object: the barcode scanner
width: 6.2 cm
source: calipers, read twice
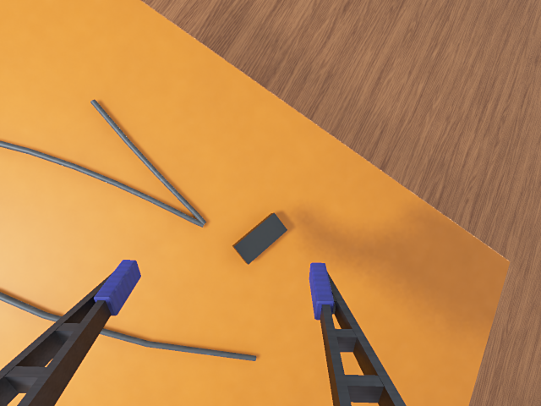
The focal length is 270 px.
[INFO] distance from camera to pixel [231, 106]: 22.9 cm.
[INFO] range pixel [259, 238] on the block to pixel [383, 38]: 124.6 cm.
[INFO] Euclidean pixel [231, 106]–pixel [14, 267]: 19.1 cm.
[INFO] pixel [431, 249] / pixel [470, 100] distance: 133.4 cm.
